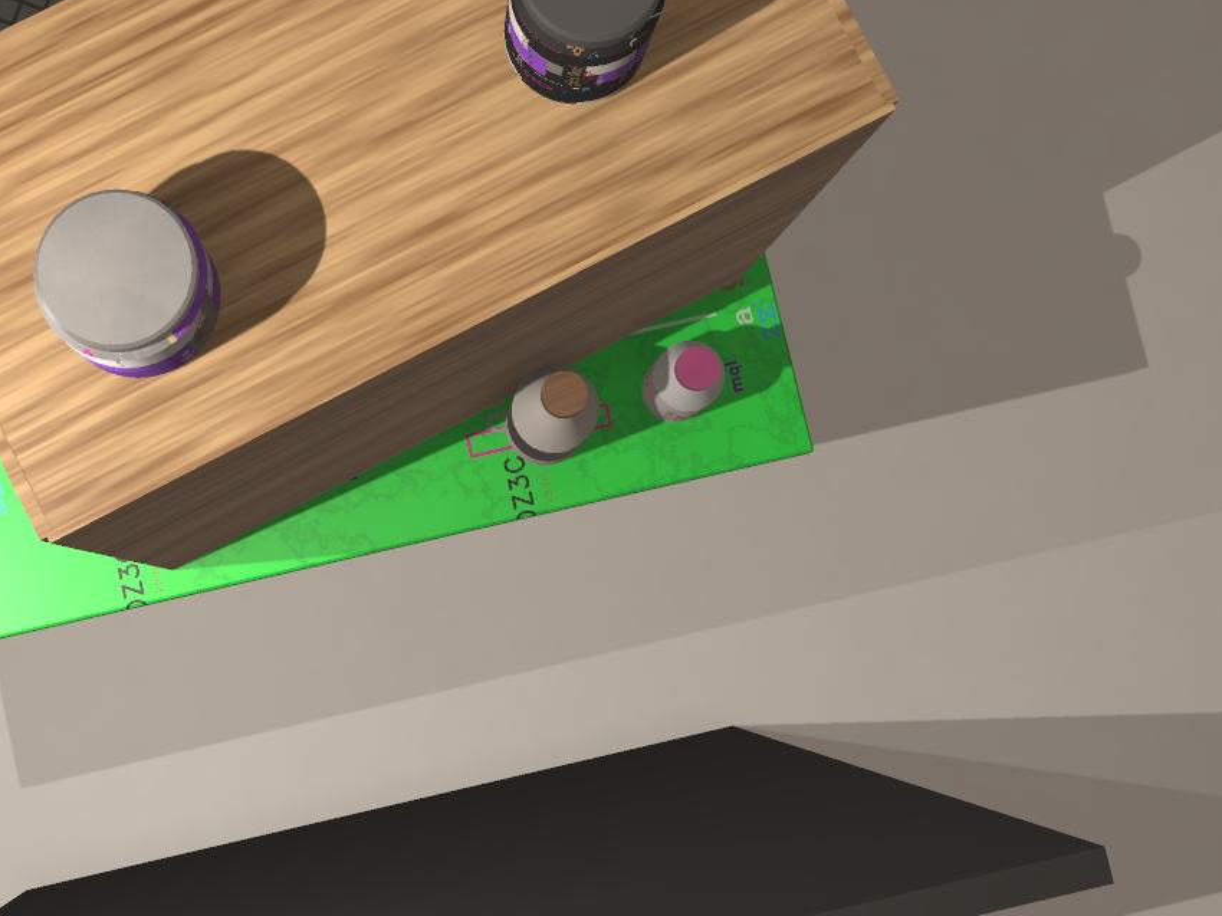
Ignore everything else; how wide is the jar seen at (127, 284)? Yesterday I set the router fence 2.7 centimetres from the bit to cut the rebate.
approx. 9.8 centimetres
